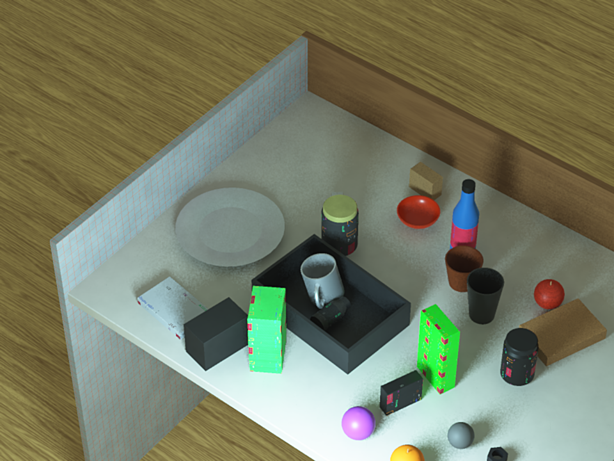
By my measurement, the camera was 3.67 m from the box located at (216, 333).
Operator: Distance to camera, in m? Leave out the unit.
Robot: 3.67
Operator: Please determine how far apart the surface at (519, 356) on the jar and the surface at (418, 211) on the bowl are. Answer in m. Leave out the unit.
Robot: 0.57
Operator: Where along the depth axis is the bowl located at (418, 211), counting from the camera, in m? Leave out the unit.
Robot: 4.05
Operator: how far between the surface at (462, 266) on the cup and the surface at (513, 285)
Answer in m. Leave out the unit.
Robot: 0.13
